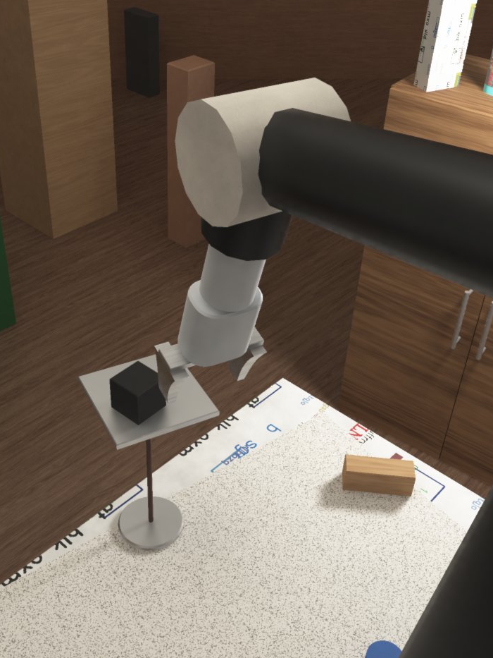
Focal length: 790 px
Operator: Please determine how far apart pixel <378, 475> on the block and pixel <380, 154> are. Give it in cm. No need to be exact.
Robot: 74 centimeters
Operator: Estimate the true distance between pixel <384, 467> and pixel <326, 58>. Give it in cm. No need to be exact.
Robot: 344 centimeters
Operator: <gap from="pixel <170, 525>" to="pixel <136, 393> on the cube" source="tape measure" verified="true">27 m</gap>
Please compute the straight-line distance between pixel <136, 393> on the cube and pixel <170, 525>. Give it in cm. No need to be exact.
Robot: Roughly 27 centimeters. The 27 m figure must have the wrong number or unit.
